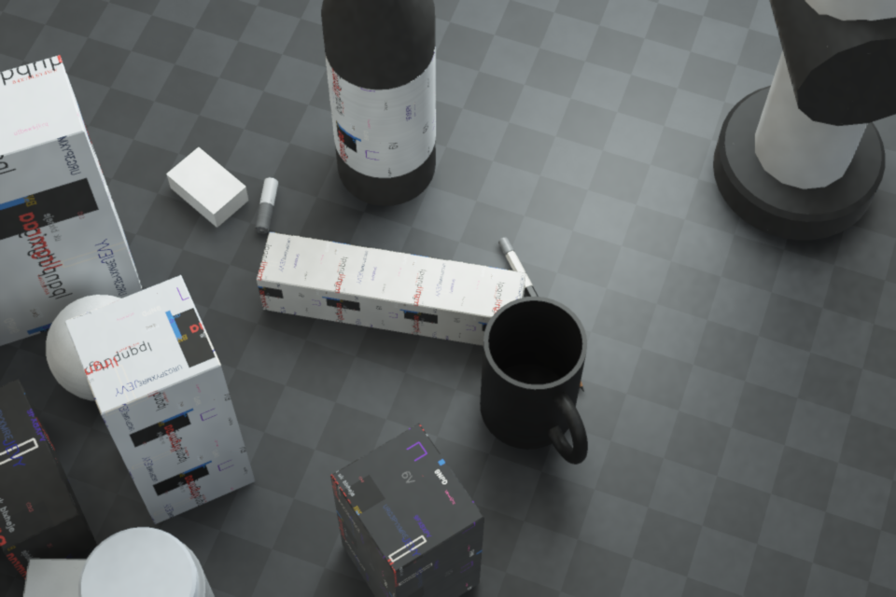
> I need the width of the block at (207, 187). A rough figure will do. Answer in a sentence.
The block at (207, 187) has a width of 4cm.
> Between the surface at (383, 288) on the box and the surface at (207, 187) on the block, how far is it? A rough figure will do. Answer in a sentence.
Measured point to point, the surface at (207, 187) on the block and the surface at (383, 288) on the box are 17cm apart.
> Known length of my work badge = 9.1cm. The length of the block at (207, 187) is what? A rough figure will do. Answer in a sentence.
The overall length of the block at (207, 187) works out to 6cm.
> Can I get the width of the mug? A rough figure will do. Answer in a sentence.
For the mug, the width is 7cm.
